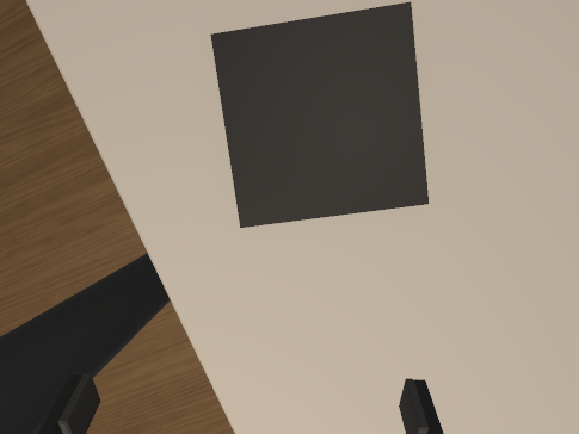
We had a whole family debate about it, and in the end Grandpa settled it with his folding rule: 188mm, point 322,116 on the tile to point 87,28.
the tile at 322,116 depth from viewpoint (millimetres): 291
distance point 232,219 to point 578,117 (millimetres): 266
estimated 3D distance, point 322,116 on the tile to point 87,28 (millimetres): 188
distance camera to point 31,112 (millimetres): 1538
